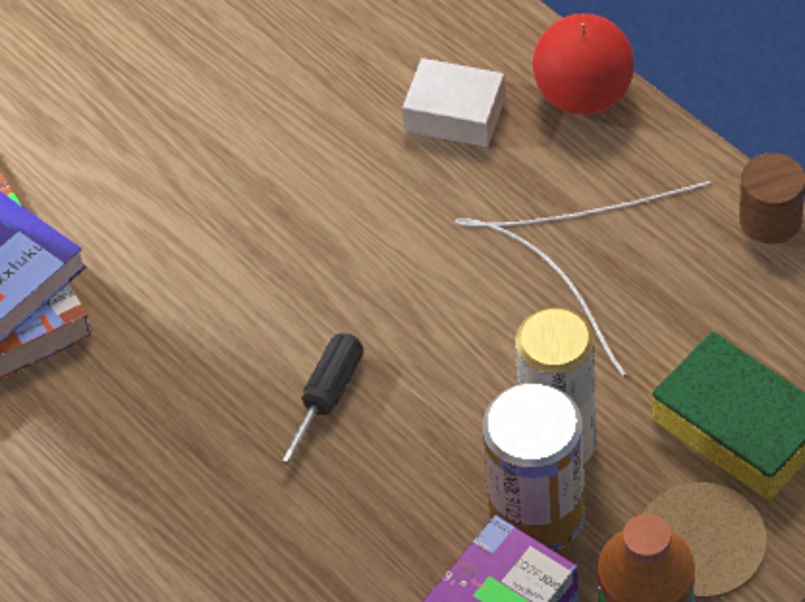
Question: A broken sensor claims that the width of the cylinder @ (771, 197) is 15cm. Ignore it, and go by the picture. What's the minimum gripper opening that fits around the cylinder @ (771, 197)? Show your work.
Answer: Distance ≈ 189.3 cm
Edges: (740, 197), (804, 197)
Span in pixels = 804 − 740 = 64 px
Focal length ≈ 2550 px
Physical span = distance × span in pixels ÷ focal length = 189.3 × 64 ÷ 2550 = 4.8 cm
